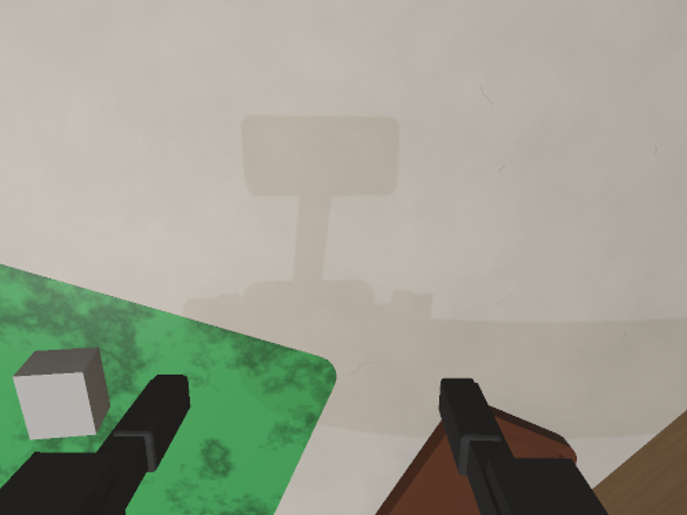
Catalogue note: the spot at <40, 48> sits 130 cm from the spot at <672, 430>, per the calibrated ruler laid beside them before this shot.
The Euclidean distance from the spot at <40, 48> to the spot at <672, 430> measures 130 cm.
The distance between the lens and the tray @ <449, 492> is 24.9 cm.
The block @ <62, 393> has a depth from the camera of 18.3 cm.
